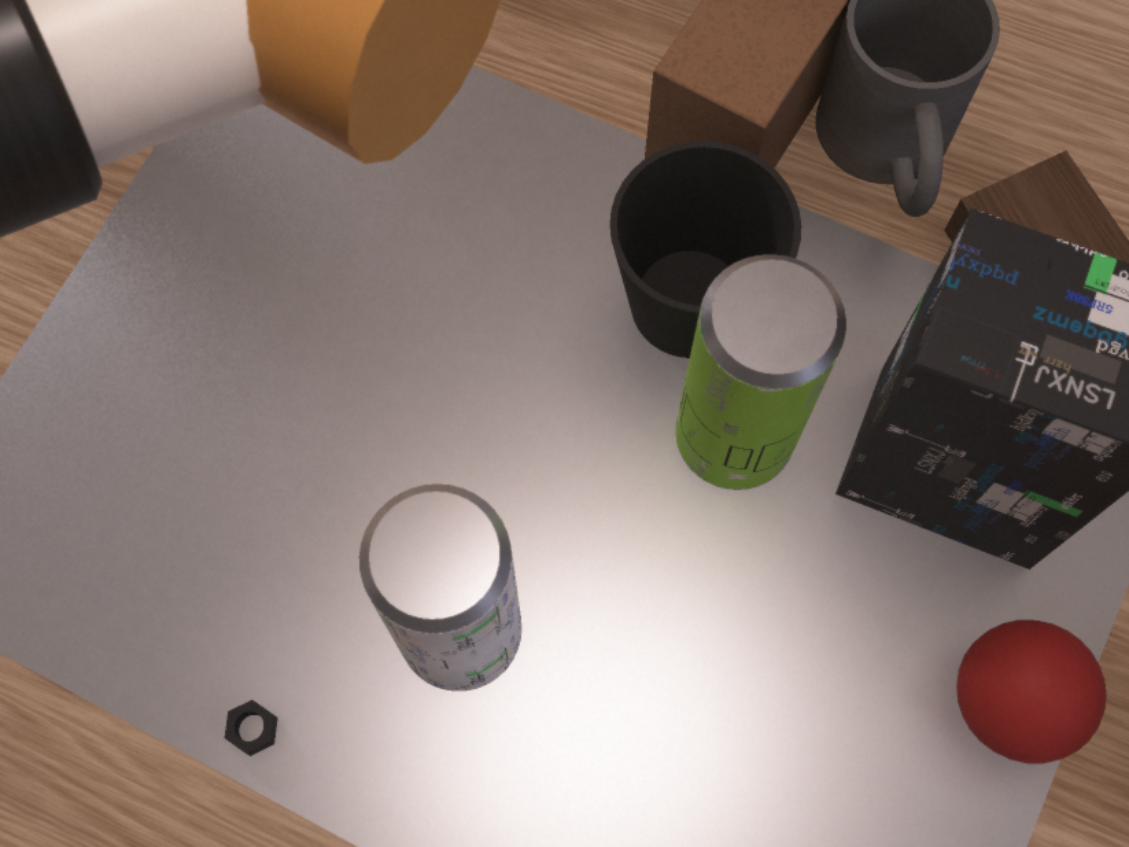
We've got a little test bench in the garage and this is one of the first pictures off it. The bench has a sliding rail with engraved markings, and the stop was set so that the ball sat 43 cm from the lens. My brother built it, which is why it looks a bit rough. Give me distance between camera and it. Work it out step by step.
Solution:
Distance: about 43.0 cm, as given
So the depth is 43.0 cm.
